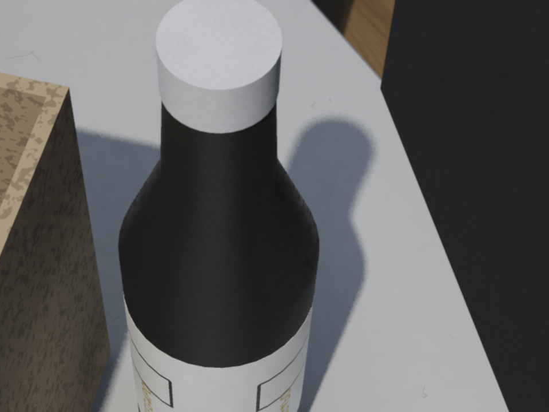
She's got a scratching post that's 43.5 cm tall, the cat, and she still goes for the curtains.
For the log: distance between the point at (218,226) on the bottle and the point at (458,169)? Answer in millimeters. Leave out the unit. 103
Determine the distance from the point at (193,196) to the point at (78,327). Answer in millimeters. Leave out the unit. 130
